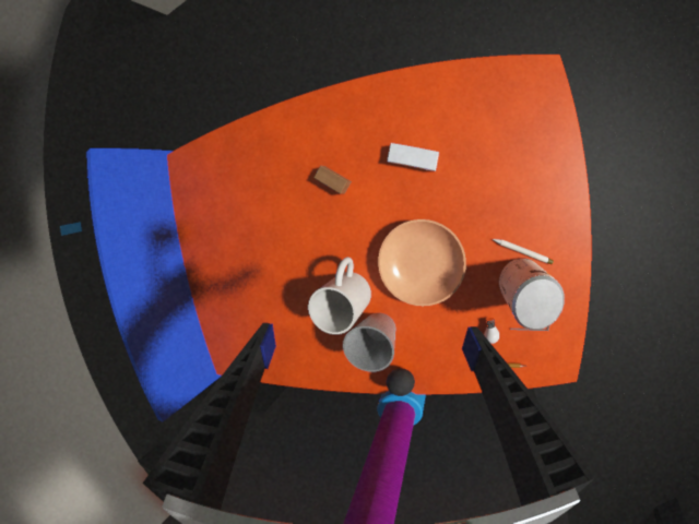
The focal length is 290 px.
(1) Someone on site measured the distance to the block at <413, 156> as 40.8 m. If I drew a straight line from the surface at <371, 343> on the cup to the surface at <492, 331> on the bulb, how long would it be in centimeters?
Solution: Approximately 20.7 cm.
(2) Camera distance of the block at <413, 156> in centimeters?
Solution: 40.8 m can't be right. It looks like about 40.8 cm.
